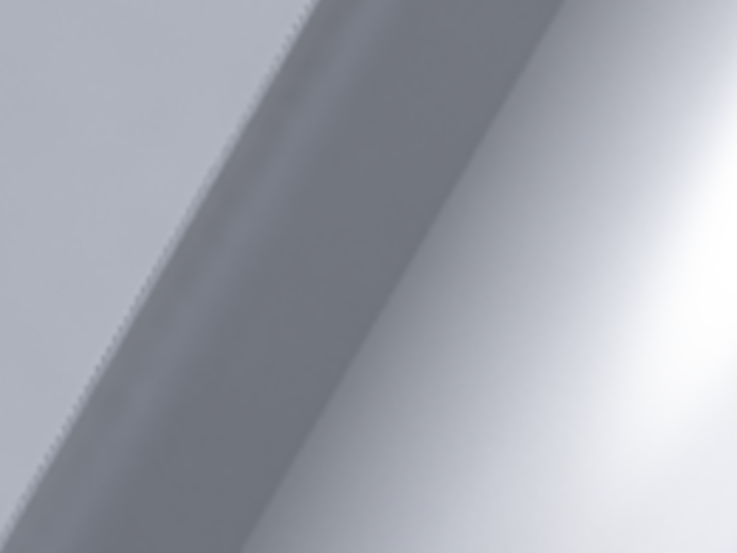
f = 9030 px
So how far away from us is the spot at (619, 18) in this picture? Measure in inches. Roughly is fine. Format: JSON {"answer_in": 31}
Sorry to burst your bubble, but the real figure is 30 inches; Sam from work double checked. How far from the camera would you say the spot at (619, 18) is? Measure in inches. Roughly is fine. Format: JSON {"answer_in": 30}
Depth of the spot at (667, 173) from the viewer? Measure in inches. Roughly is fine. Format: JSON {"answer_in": 30}
